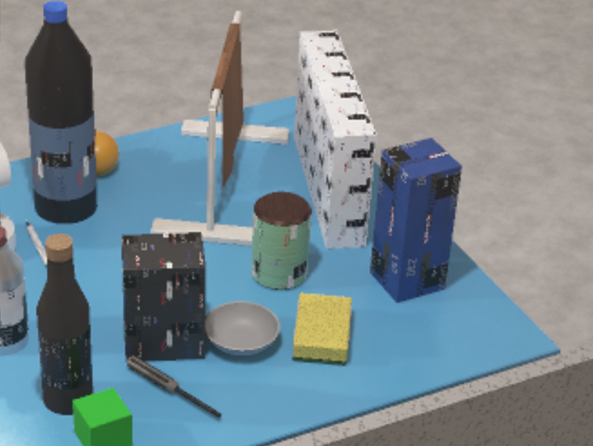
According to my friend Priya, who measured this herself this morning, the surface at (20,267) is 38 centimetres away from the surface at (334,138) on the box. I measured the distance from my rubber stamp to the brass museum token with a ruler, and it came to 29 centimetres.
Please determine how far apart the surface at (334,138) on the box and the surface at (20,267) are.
38 centimetres
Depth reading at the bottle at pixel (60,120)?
about 167 centimetres
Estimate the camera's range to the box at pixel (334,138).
about 165 centimetres
